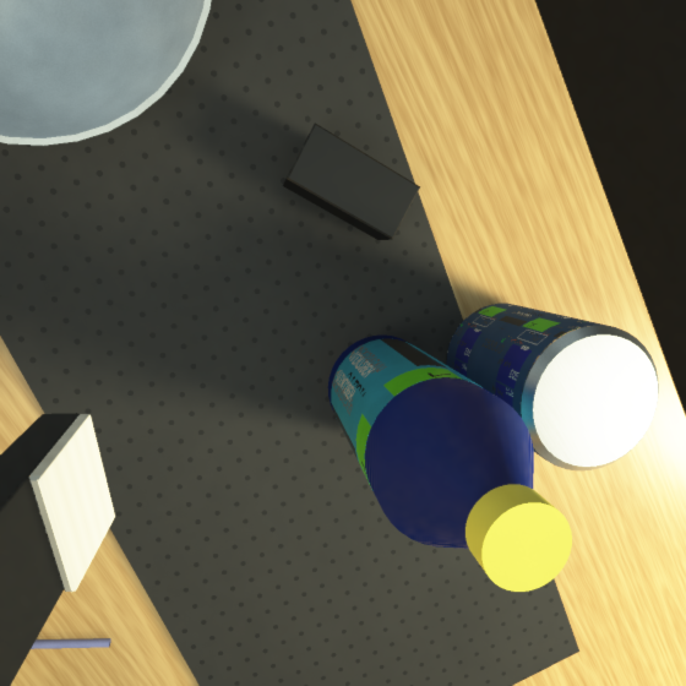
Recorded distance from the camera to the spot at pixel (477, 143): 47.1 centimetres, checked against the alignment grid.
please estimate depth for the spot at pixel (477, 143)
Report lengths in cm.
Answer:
47.1
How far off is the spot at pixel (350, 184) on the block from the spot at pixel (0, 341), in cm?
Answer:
30.8
